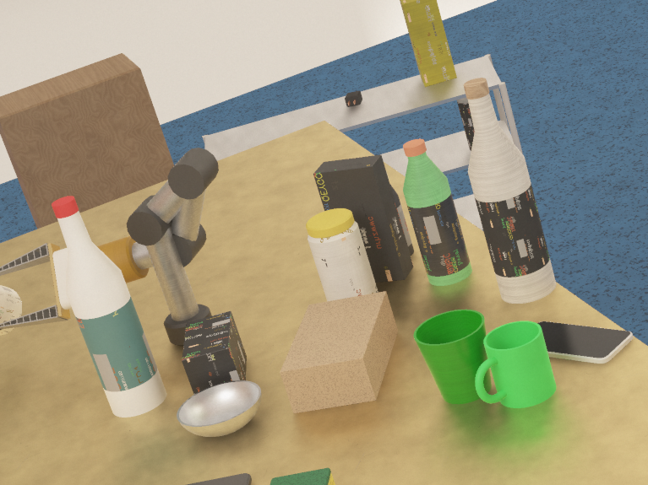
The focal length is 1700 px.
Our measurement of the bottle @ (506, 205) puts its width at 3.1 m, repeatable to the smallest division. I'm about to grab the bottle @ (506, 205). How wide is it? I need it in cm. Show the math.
3.1 m can't be right, so I'll go by the picture.
Distance ≈ 220.4 cm
Opposite edges: (475, 197), (530, 183)
Size in pixels = √((530 - 475)² + (197 - 183)²) = 57 px
Actual size = distance · size in pixels / focal length = 220.4 · 57 / 1700 = 7.4 cm
